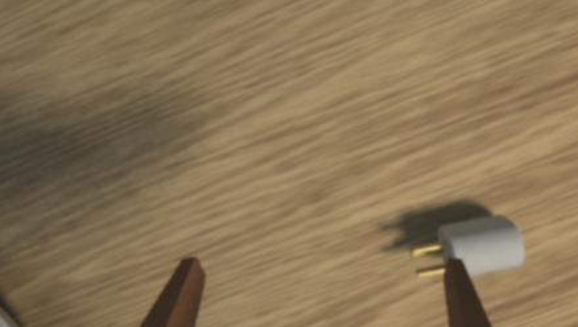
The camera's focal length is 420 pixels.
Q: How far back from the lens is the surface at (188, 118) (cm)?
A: 22.9 cm
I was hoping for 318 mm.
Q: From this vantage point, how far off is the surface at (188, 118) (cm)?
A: 22.9 cm
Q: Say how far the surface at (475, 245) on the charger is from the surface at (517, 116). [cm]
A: 7.3 cm
